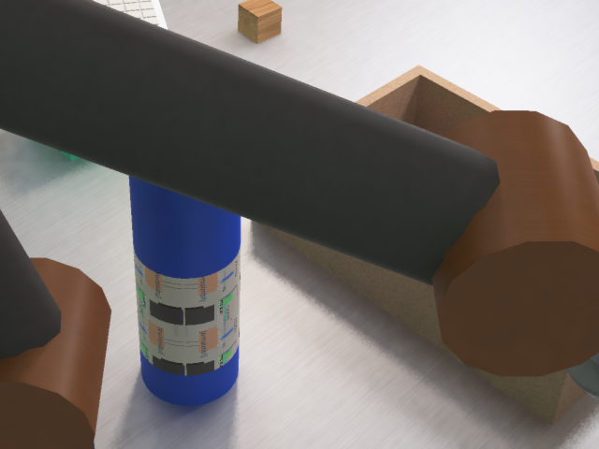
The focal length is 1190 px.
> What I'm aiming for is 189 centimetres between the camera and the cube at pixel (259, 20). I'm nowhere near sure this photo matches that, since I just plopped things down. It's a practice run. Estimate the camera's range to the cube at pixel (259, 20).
about 147.2 centimetres
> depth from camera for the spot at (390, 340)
about 111.9 centimetres
